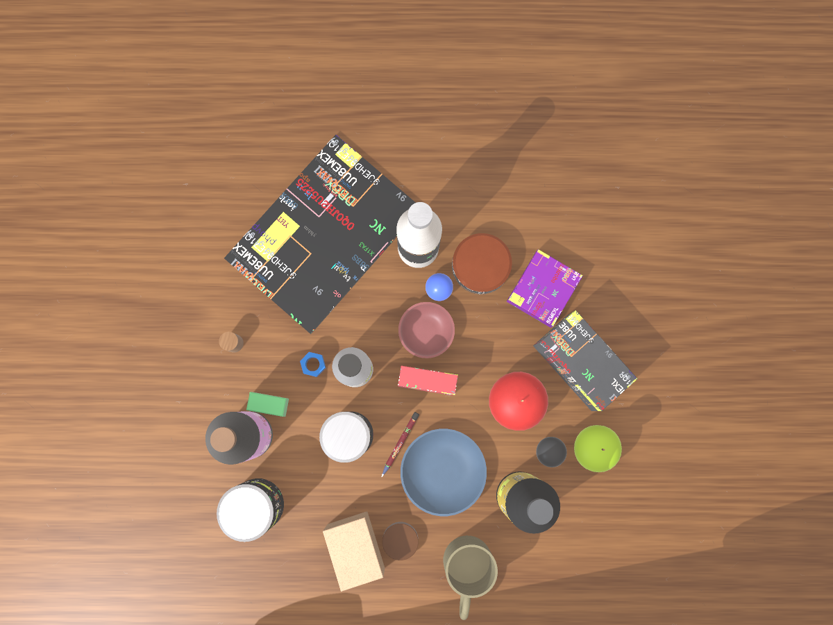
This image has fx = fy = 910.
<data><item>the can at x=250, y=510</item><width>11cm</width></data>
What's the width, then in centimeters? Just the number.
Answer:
11
